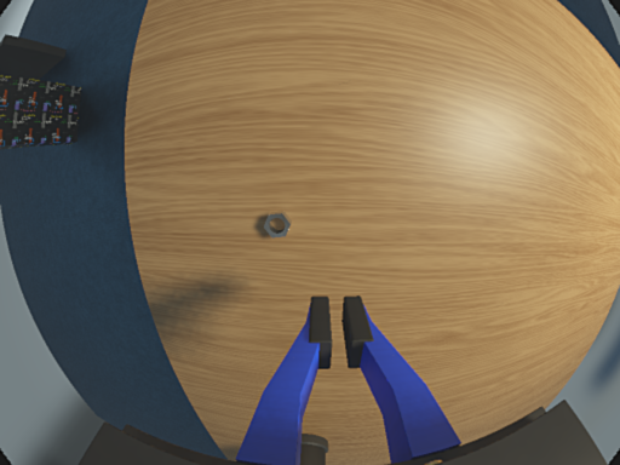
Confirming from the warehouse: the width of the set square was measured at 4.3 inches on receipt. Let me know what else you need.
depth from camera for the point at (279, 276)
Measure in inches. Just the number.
8.2
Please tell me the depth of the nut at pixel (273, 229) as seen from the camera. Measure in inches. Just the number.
7.6
